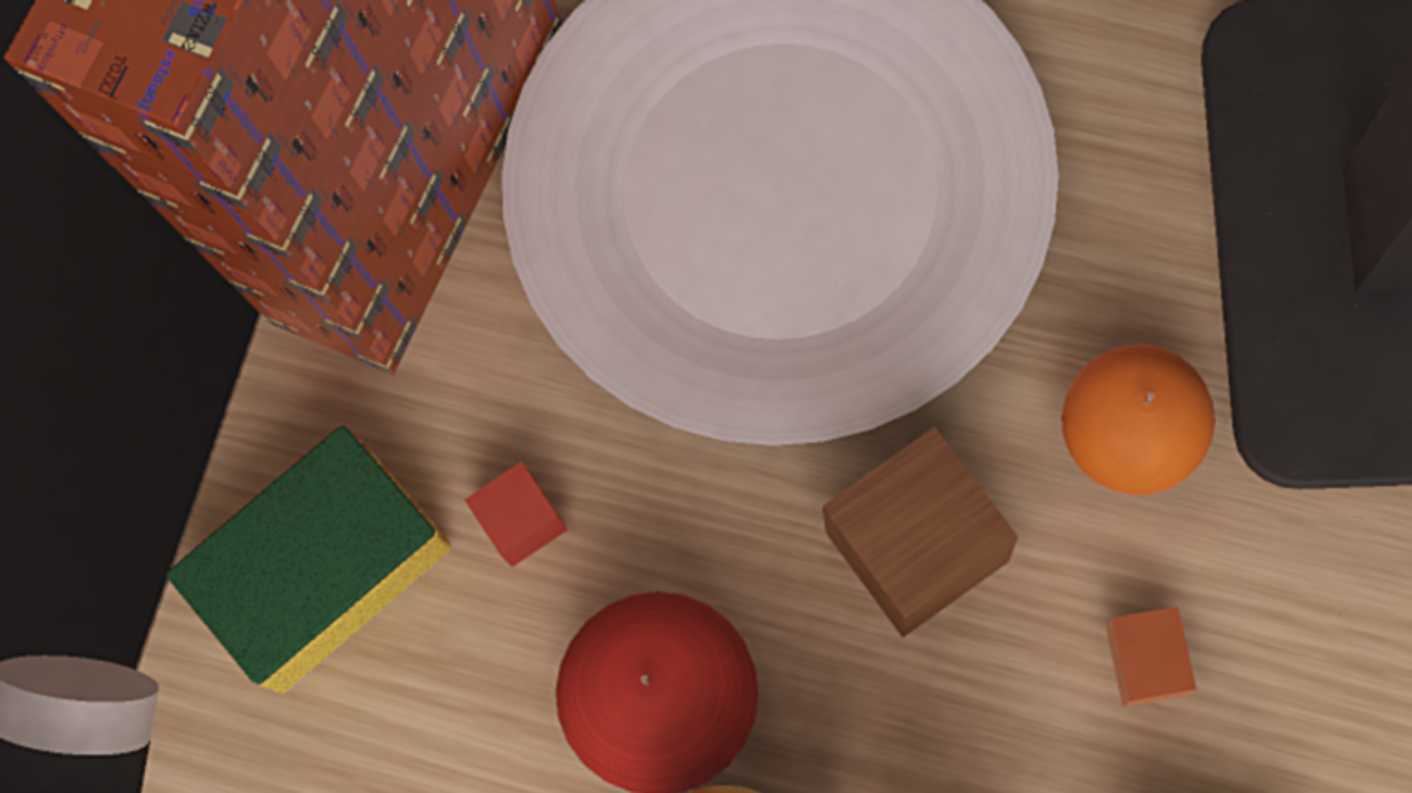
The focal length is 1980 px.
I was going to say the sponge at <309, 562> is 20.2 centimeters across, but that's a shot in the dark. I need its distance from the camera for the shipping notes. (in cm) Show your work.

Real span ≈ 9.4 cm
Endpoints: (217, 639), (397, 485)
Span in the image = √((397 − 217)² + (639 − 485)²) = 237 px
Depth = focal length × real span ÷ span in the image = 1980 × 9.4 ÷ 237 = 78.5 cm
